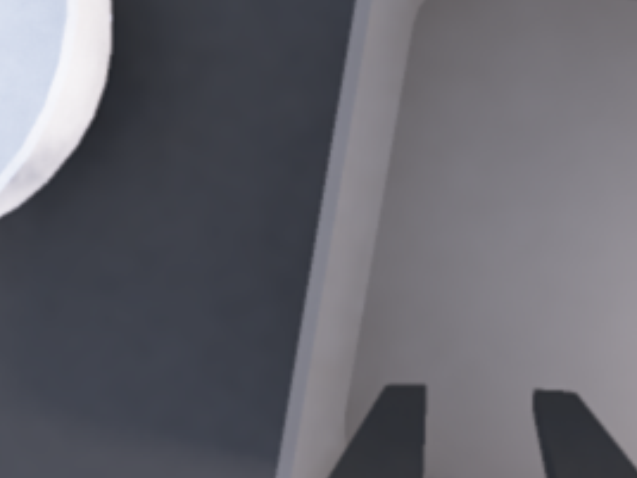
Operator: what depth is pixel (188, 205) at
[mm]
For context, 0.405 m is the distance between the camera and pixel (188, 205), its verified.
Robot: 405 mm.
